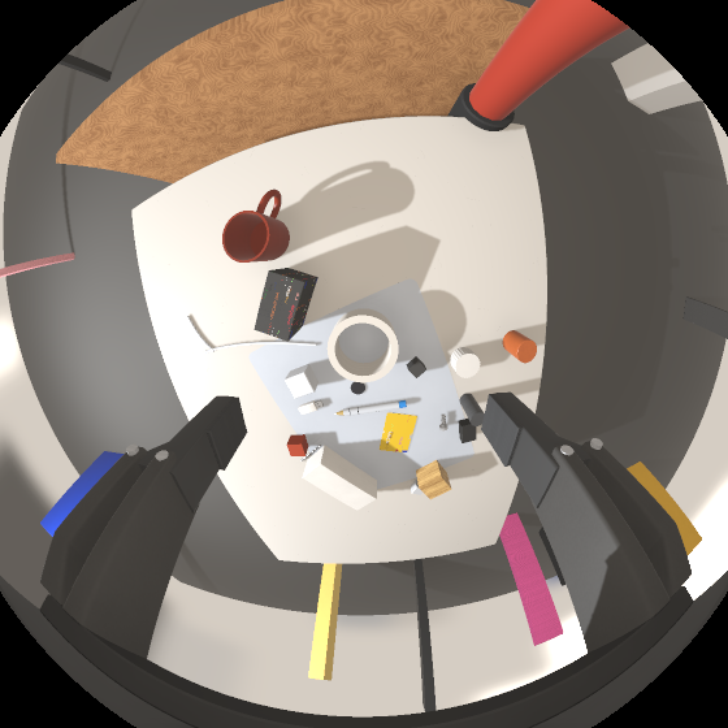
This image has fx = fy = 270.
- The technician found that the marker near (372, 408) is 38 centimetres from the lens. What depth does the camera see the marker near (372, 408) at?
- 38 centimetres.
